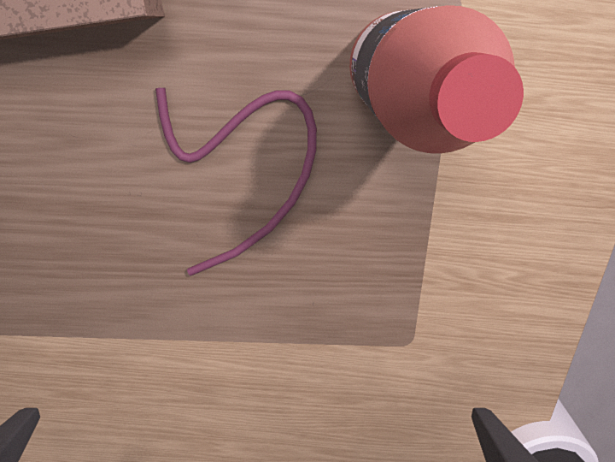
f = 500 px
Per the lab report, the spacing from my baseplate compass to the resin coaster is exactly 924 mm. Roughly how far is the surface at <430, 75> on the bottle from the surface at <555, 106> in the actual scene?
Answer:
192 mm
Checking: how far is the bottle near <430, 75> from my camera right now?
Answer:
193 mm
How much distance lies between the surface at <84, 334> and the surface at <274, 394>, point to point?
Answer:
163 mm
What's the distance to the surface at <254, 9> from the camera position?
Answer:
315 mm
